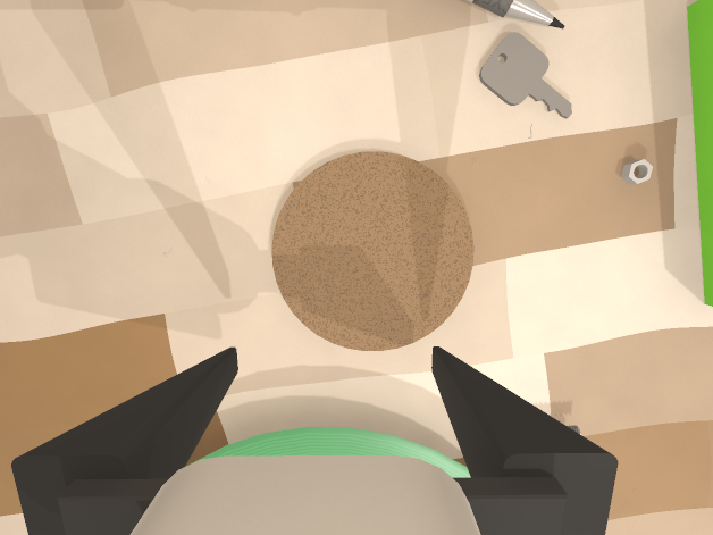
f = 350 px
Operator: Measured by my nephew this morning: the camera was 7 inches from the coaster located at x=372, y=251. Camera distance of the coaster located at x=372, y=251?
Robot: 7 inches
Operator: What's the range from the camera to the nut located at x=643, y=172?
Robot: 6.7 inches
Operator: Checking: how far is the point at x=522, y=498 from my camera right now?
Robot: 3.3 inches
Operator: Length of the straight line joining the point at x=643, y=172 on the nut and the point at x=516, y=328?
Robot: 3.8 inches
